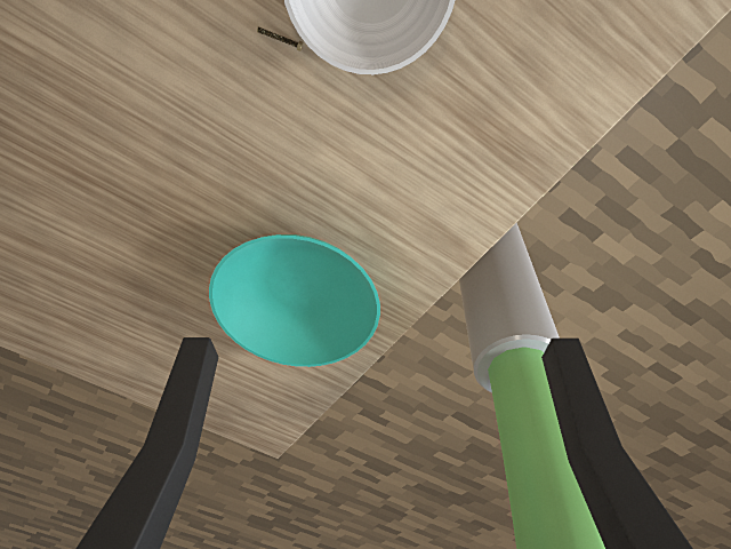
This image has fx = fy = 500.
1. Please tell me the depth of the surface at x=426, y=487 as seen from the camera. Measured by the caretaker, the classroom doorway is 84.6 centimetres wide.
About 234.7 centimetres
